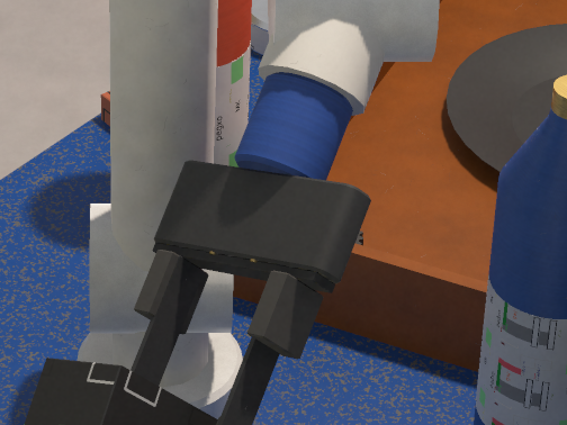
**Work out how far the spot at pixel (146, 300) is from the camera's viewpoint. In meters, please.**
1.54 m

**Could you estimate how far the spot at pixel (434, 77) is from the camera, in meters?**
2.2 m

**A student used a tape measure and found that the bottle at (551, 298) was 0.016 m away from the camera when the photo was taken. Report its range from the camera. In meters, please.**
I think there's been a mix-up: it looks like 1.69 m, not 0.016 m.

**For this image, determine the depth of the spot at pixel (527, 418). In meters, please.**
1.75 m

